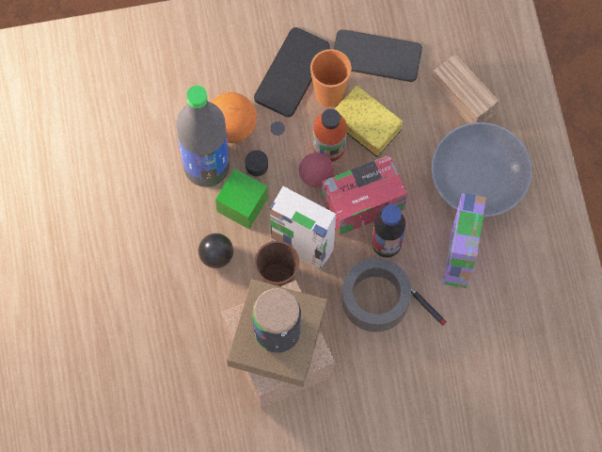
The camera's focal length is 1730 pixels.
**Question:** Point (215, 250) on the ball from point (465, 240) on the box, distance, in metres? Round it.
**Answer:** Straight line: 0.4 meters.

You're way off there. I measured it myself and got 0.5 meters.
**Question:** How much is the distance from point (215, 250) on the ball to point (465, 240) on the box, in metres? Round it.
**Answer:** It comes to 0.5 meters.

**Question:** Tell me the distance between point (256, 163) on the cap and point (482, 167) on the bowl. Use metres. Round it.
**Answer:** 0.5 meters

